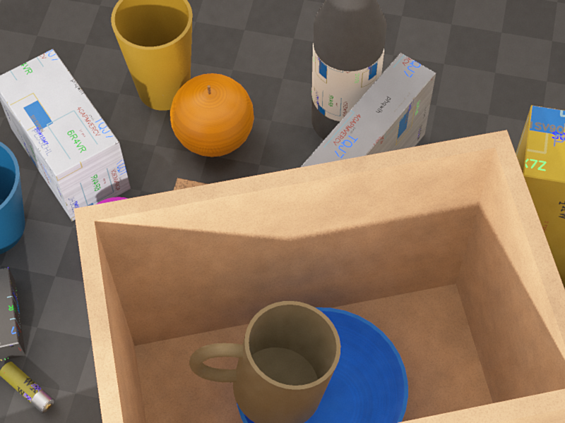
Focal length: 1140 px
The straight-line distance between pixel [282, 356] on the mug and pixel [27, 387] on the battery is 8 inches.
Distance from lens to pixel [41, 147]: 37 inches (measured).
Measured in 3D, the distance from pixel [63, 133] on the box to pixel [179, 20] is 6 inches.
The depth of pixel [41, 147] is 37 inches.
